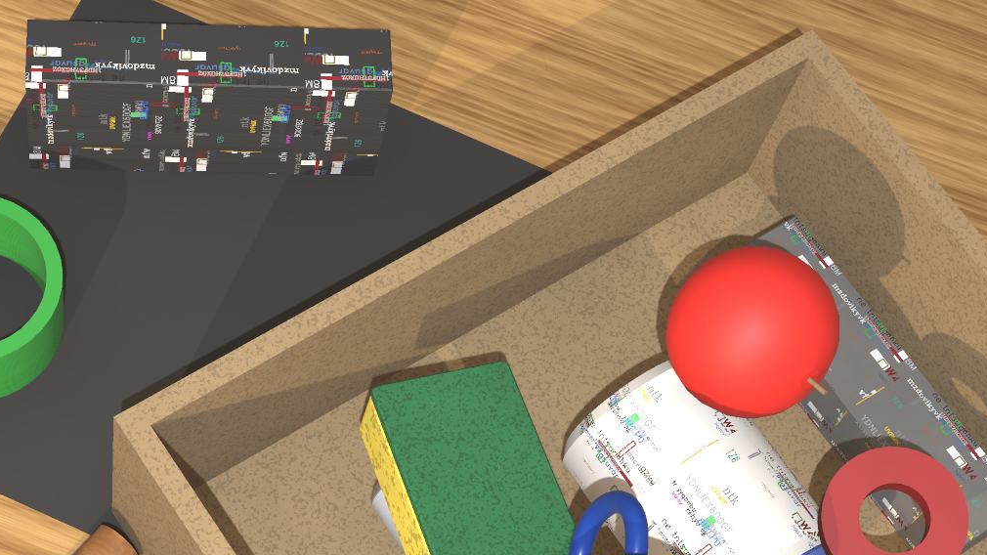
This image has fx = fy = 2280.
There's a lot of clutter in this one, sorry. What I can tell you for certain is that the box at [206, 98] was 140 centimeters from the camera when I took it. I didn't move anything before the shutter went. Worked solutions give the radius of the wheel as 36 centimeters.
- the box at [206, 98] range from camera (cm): 140
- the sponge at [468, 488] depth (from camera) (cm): 127.8
